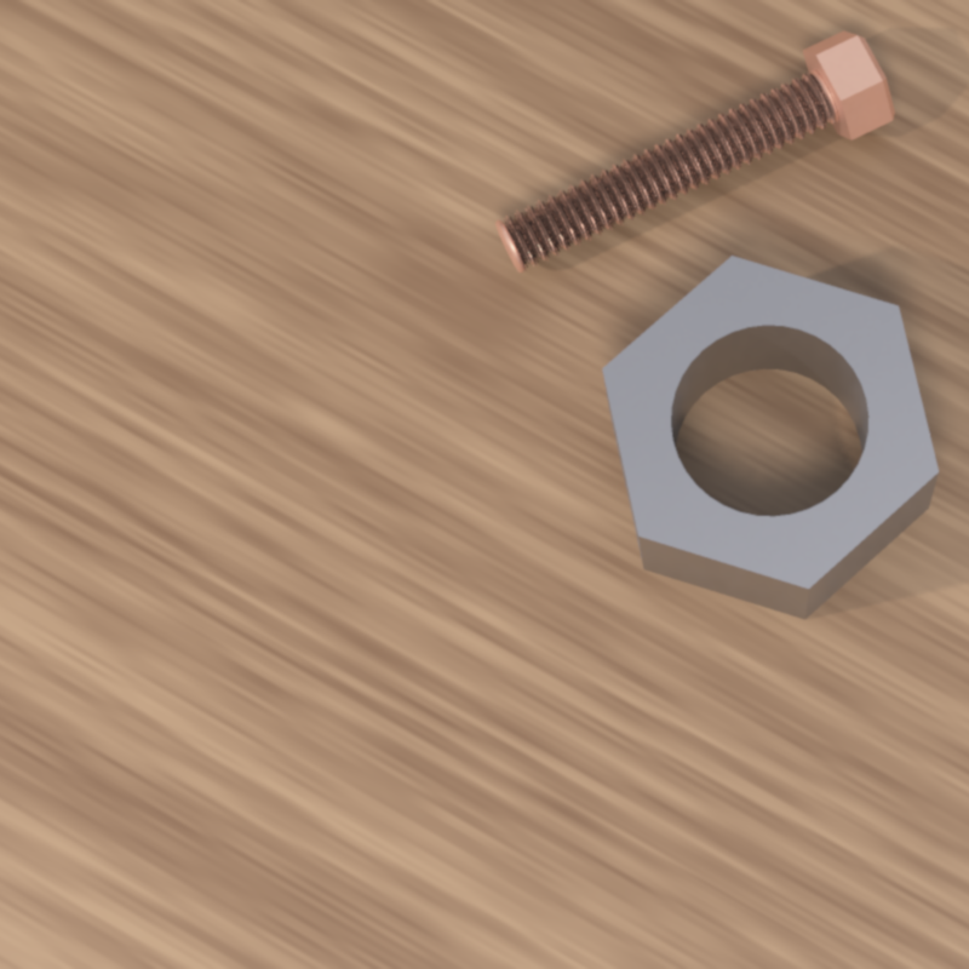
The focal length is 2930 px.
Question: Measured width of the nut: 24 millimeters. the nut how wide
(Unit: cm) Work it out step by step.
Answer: True span = 2.4 cm, as given
There's nothing to calculate: the width is 2.4 cm.
